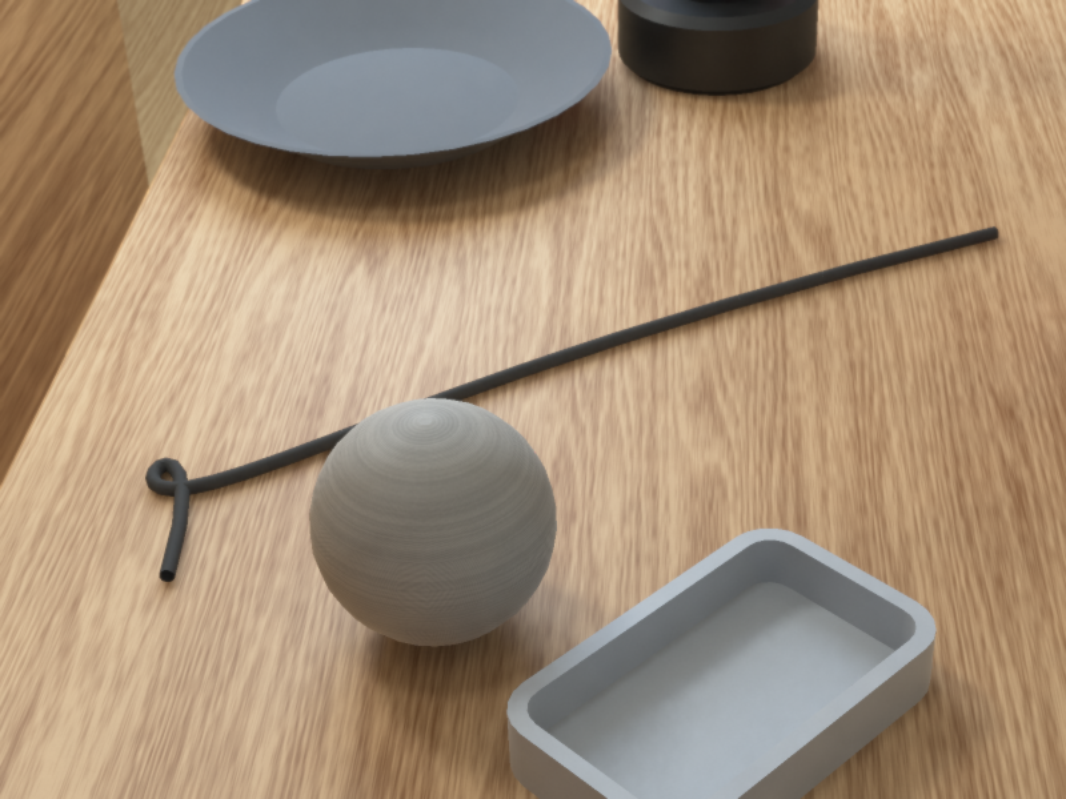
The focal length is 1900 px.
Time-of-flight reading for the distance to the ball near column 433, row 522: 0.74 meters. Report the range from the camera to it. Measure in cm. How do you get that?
Distance from the camera ≈ 74.0 cm (your figure)
There's nothing to calculate: the depth is 74.0 cm.
